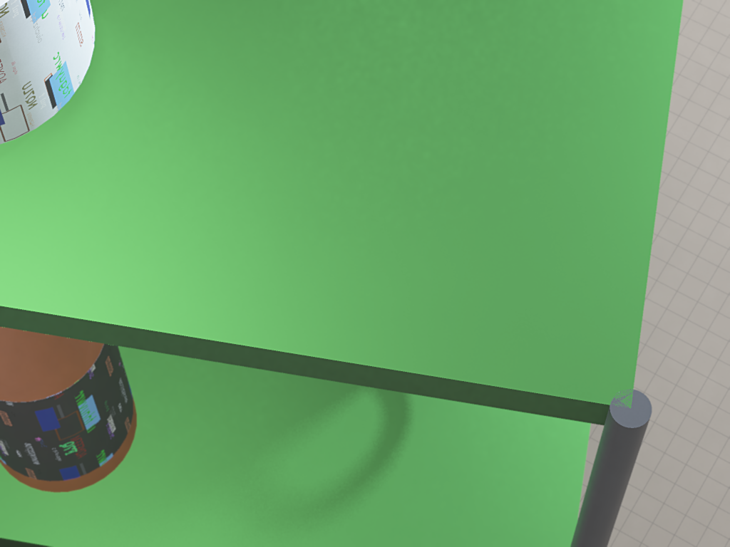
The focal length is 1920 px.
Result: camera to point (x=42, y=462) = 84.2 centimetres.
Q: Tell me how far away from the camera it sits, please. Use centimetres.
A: 84.2 centimetres.
